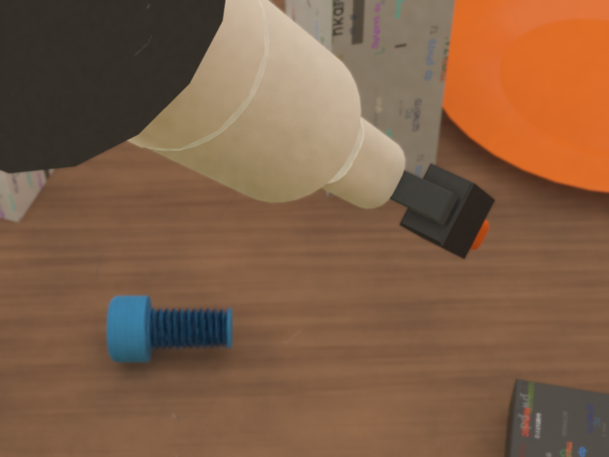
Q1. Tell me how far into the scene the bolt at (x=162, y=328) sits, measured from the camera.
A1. 51.6cm

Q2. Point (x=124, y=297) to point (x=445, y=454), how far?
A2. 16.3cm

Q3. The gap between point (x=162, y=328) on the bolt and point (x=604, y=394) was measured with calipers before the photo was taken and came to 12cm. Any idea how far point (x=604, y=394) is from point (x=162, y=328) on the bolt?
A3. 12cm

